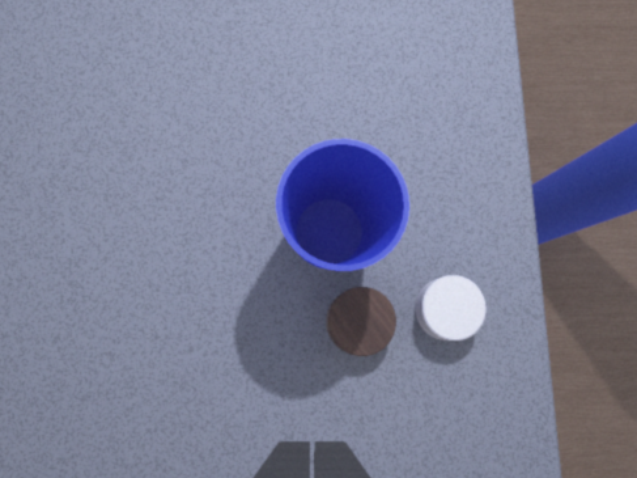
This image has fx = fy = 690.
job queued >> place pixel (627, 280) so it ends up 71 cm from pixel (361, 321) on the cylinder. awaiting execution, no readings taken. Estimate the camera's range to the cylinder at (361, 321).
Around 46.7 cm.
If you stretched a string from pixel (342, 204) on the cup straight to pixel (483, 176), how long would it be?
Around 10.9 cm.
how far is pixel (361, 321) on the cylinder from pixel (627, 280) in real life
Around 83.5 cm.
